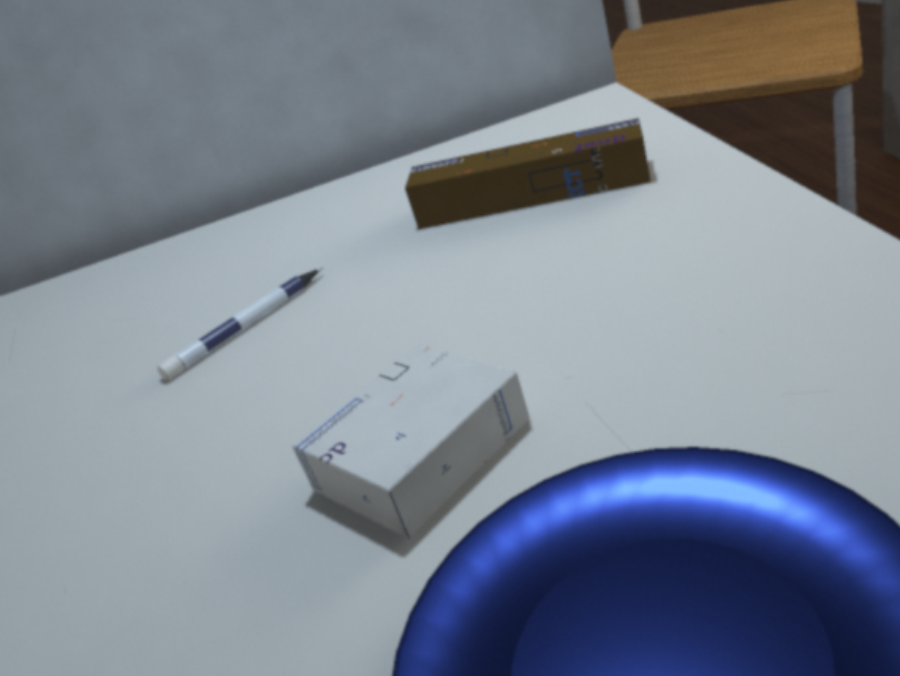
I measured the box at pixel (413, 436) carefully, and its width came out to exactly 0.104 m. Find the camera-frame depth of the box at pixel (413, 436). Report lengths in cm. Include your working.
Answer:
True size = 10.4 cm (as stated)
Edges: (339, 502), (482, 363)
Size in pixels = sqrt((482 - 339)**2 + (502 - 363)**2) = 199 px
Focal length ~ 880 px
Depth = focal length * true size / size in pixels = 880 * 10.4 / 199 = 46.0 cm
